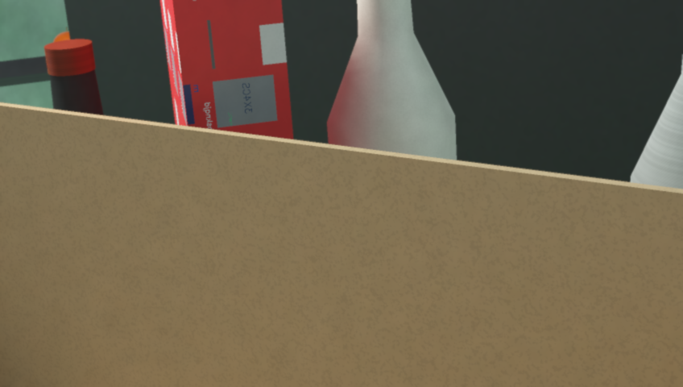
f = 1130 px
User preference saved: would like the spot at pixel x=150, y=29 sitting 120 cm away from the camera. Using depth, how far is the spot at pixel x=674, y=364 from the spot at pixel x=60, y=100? Approximately 43.1 cm
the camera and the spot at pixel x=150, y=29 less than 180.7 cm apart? Yes
